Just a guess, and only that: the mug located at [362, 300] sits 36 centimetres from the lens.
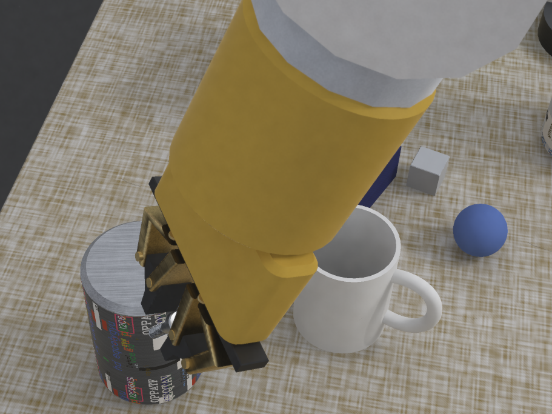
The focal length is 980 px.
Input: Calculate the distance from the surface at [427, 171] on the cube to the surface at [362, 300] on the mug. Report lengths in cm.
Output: 17 centimetres
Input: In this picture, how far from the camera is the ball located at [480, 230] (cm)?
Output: 71.9 centimetres
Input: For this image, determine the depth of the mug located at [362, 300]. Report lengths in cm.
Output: 64.1 centimetres
